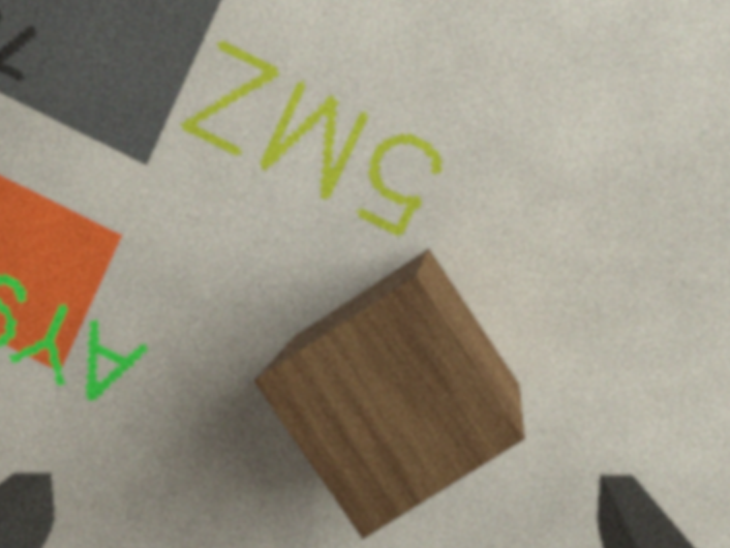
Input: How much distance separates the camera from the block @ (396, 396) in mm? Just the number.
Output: 159
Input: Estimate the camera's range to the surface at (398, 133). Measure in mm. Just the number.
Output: 183
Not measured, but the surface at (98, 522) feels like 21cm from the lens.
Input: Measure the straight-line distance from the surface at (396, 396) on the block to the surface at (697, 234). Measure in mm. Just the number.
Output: 66
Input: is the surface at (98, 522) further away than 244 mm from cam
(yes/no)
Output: no
